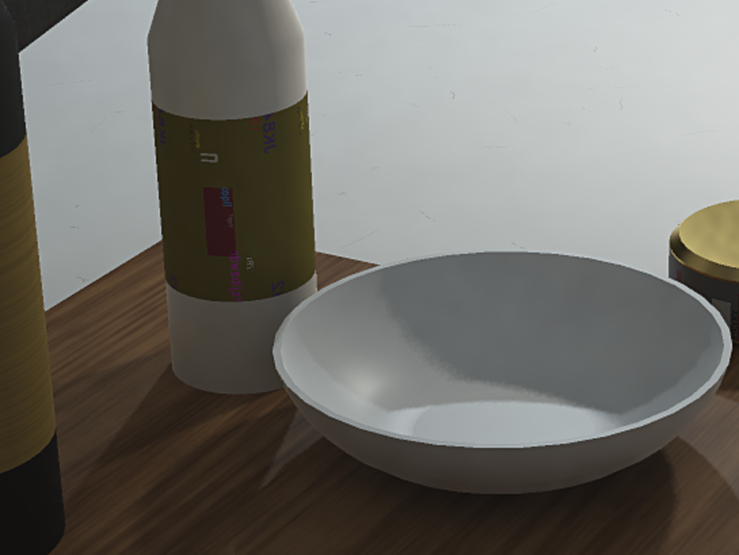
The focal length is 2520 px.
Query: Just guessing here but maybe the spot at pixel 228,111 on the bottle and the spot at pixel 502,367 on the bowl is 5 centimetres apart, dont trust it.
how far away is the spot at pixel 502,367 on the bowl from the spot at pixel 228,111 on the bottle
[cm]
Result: approximately 15.1 centimetres
